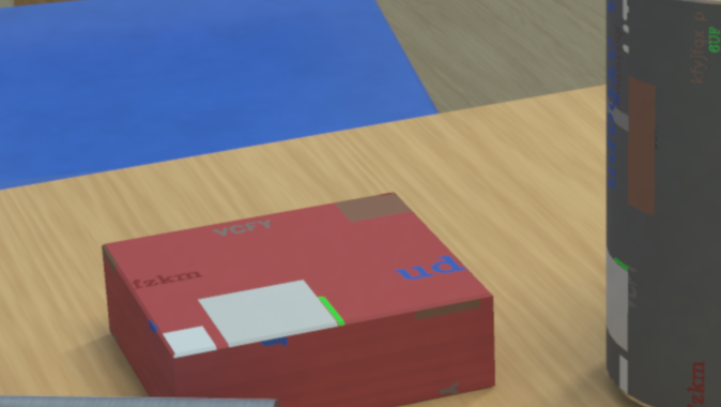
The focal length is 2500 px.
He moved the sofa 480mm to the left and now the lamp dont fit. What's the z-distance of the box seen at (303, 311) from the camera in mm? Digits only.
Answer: 654
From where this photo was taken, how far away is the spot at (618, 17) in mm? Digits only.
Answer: 617
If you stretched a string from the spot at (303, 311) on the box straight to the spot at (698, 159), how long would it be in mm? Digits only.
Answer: 113
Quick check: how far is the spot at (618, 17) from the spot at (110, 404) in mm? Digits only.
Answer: 157
